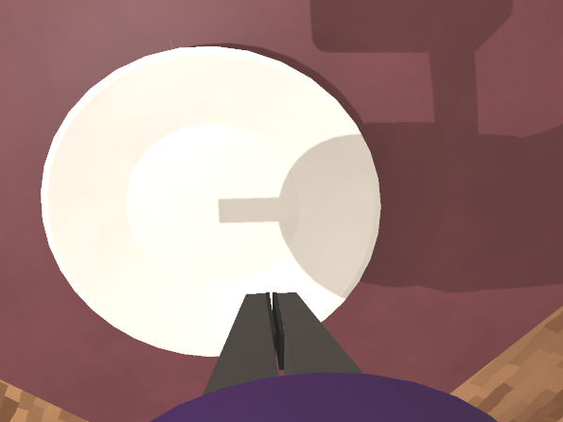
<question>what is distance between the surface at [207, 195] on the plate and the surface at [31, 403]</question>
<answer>Around 0.202 m.</answer>
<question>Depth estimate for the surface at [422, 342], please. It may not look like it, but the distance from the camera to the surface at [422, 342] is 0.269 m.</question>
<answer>0.269 m.</answer>
